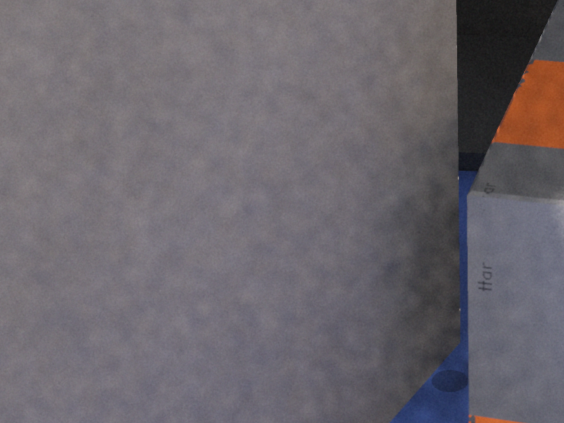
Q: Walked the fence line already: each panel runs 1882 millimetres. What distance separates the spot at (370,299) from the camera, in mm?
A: 360 millimetres or so.
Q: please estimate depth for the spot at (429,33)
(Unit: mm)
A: Around 355 millimetres.
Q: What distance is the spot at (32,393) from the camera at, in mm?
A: 258 millimetres.
